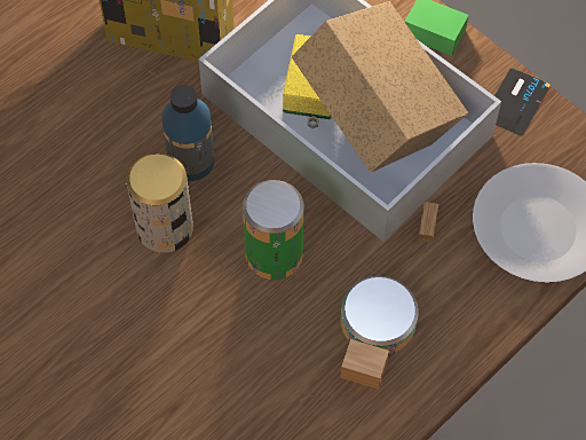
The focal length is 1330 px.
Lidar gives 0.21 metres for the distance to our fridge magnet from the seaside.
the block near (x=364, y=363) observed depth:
1.44 metres
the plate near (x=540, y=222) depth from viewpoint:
1.56 metres
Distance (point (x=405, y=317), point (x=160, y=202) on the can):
0.3 metres
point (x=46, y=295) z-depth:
1.51 metres
